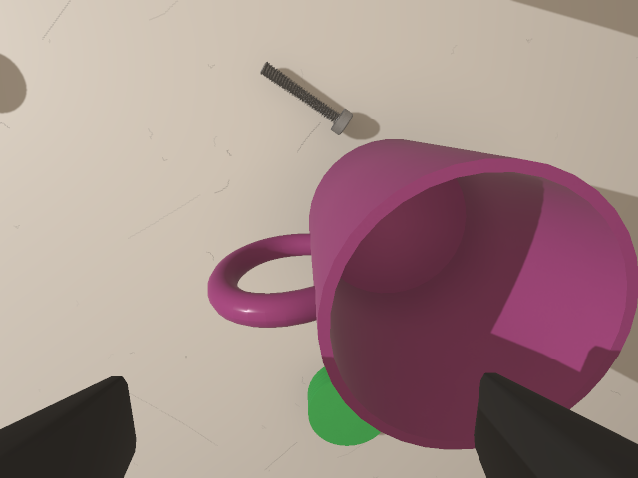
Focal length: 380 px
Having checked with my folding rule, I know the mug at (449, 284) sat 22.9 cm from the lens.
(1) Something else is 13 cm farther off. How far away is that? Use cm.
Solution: That would be 35.9 cm.
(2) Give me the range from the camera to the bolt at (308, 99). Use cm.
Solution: The camera is 20.7 cm from the bolt at (308, 99).
